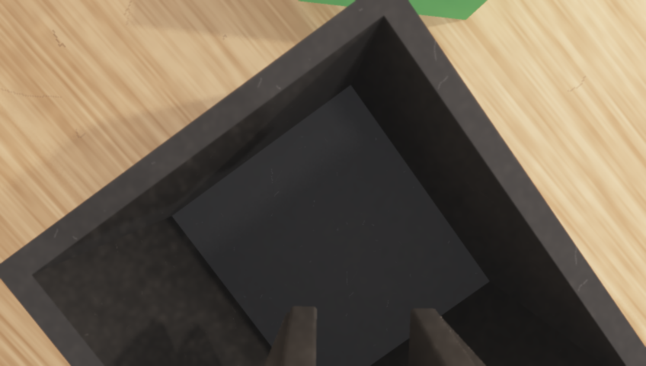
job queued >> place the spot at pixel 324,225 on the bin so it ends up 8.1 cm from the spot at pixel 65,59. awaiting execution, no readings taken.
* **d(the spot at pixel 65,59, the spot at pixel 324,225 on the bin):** 13.2 cm
